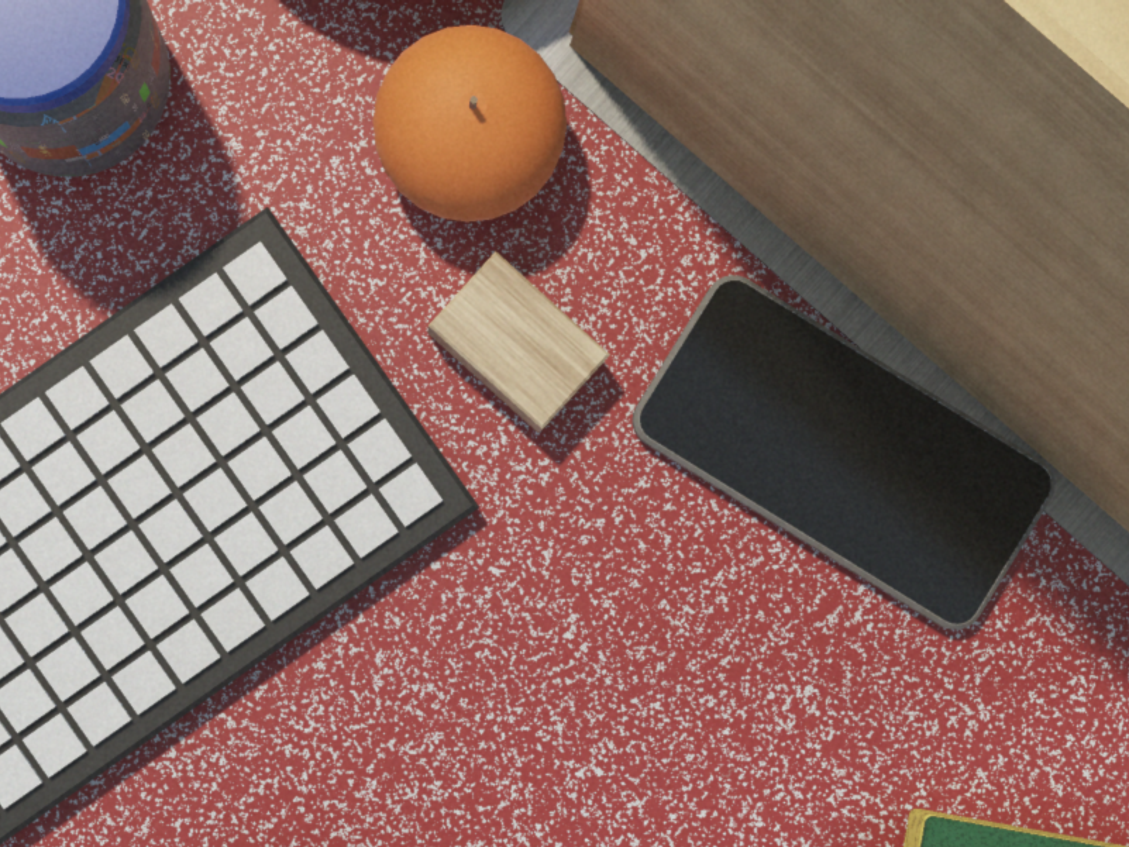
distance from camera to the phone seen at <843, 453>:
80.8 centimetres
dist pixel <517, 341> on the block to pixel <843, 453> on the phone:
12.3 centimetres
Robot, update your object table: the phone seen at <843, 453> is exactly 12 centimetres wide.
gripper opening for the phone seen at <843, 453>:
12 centimetres
